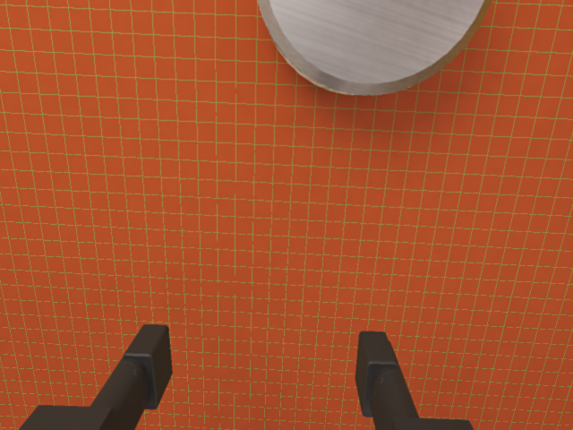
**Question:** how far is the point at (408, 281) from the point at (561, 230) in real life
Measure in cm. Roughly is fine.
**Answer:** The distance is about 8 centimetres.

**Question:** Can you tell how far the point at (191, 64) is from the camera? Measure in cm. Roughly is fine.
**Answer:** The point at (191, 64) sits about 17 centimetres away.

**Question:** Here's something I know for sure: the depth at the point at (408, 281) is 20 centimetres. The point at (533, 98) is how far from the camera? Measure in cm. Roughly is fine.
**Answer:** Depth: 17 centimetres.

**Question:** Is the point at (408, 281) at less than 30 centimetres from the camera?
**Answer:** Yep.

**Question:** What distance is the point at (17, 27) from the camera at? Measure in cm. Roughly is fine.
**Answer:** Depth: 17 centimetres.

